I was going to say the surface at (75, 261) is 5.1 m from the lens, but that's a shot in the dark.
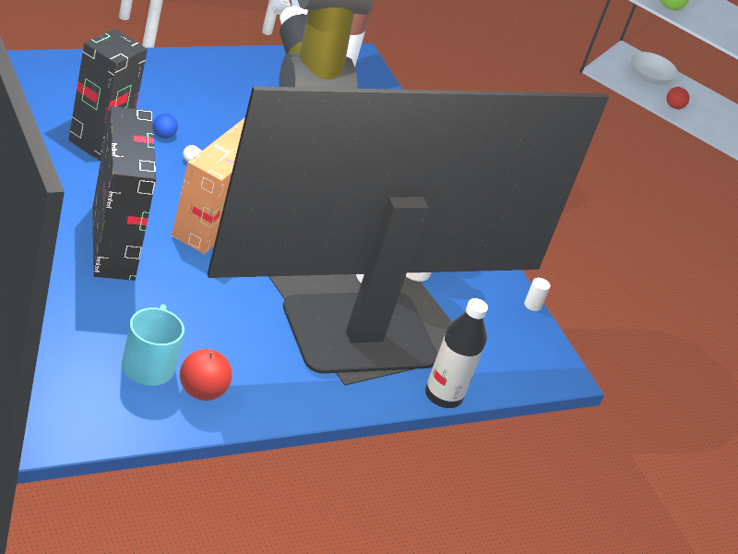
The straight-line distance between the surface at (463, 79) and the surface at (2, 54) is 2.51 m.
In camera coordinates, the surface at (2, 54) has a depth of 2.1 m.
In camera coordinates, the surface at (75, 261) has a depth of 2.59 m.
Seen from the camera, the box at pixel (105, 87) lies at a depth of 2.7 m.
